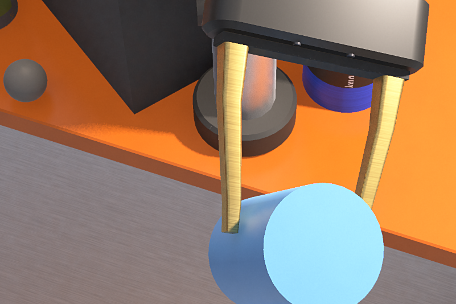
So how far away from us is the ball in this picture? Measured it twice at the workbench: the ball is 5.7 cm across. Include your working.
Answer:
Real size = 5.7 cm (from the question)
Edges: (3, 80), (46, 80)
Size in pixels = 46 - 3 = 43 px
Focal length ≈ 1130 px
Distance = focal length × real size / size in pixels = 1130 × 5.7 / 43 = 149.8 cm
